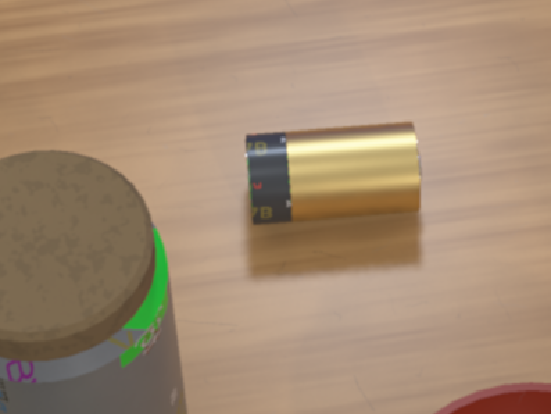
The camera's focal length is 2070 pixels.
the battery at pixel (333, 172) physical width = 3.2 centimetres
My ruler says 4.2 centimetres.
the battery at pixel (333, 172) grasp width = 4.2 centimetres
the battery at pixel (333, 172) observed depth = 96.9 centimetres
